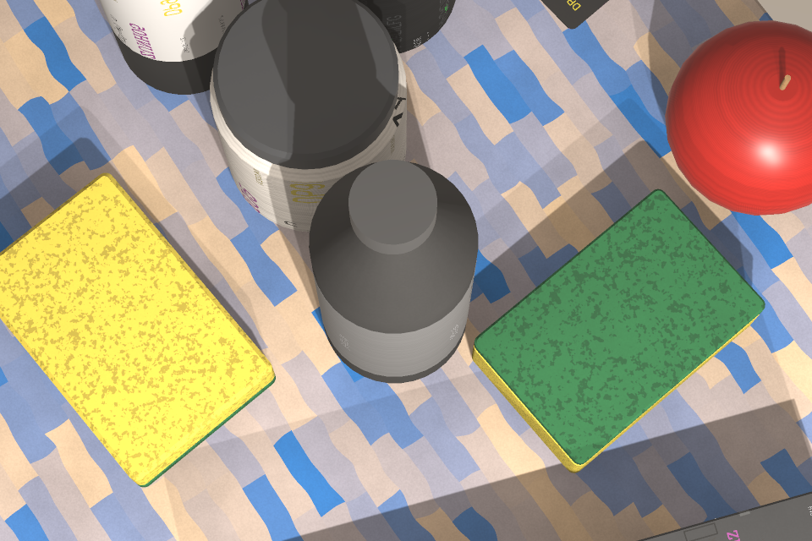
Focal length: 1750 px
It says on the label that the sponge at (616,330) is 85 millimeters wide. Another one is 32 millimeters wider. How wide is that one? 117 millimeters
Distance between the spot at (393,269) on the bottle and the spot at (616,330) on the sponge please 176 millimeters
